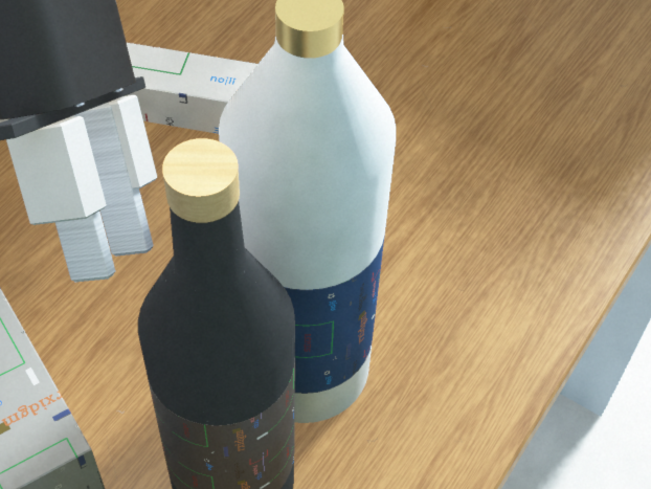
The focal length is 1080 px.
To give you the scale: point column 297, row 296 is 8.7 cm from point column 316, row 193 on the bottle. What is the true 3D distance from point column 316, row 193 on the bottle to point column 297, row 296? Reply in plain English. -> The direct distance between point column 316, row 193 on the bottle and point column 297, row 296 works out to 8.7 cm.
